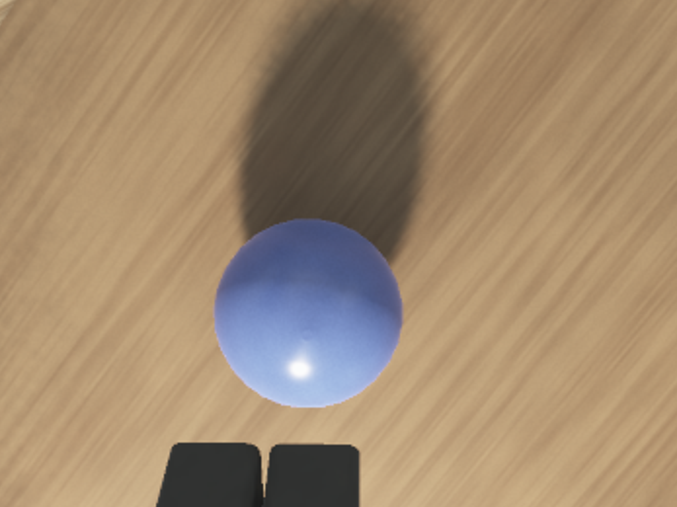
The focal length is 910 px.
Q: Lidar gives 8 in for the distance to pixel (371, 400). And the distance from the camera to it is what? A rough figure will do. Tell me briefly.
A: Based on your figure, 8 in.
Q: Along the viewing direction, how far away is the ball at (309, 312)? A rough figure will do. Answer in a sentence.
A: That's 6 in.
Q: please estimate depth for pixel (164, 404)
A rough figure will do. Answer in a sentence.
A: That's 8 in.
